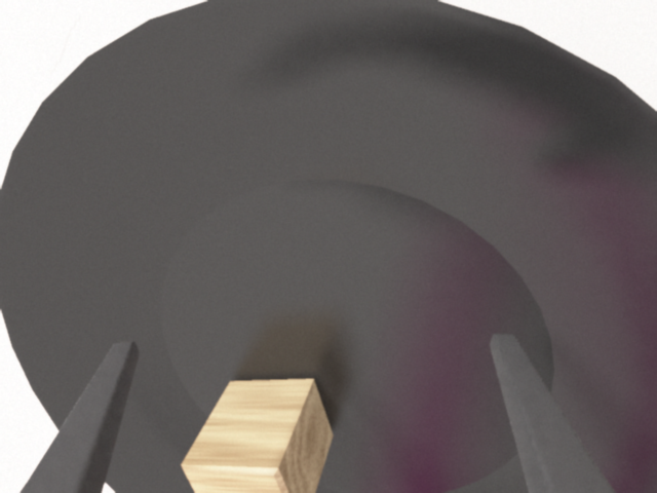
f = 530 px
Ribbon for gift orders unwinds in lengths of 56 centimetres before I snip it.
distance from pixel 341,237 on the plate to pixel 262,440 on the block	7 centimetres
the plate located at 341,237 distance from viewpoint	16.1 centimetres
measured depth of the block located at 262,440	17 centimetres
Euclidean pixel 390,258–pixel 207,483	9.2 centimetres
